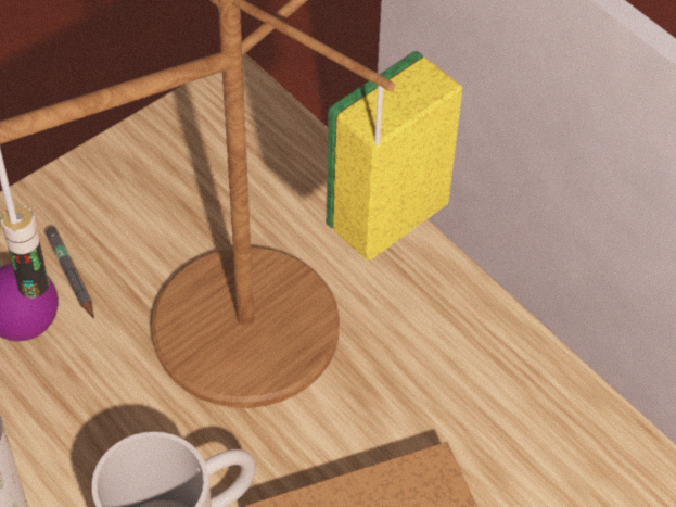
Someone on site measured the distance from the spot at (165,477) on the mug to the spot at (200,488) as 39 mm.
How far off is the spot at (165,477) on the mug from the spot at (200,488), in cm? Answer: 3.9 cm.
